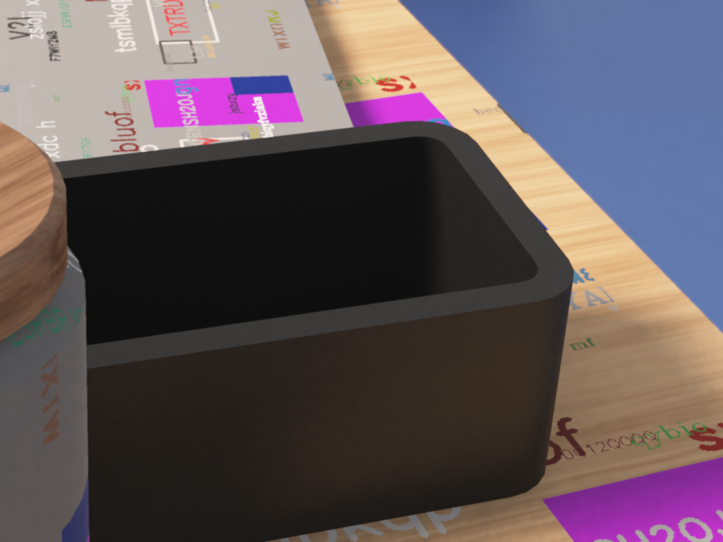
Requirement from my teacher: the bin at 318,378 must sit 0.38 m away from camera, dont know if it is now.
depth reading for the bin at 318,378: 0.419 m
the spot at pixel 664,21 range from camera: 2.612 m
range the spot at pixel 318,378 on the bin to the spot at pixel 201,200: 0.075 m
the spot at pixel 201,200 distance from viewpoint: 0.475 m
